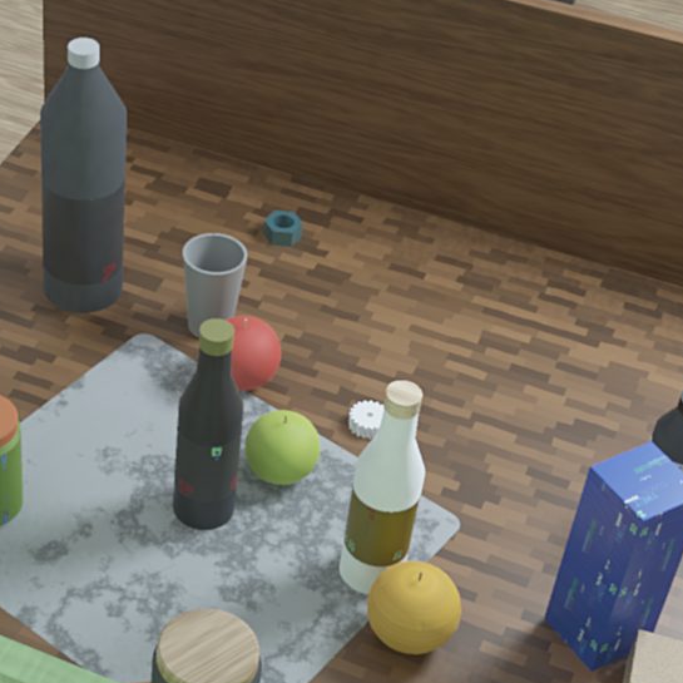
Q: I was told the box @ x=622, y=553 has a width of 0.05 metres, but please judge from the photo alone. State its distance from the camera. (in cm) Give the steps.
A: True span: about 9.4 cm
Endpoints: (569, 537), (674, 576)
Span in pixels = sqrt((674 - 569)^2 + (576 - 537)^2) = 112 px
Focal length: about 1700 px
Distance = focal length * true span / span in pixels = 1700 * 9.4 / 112 = 142.7 cm
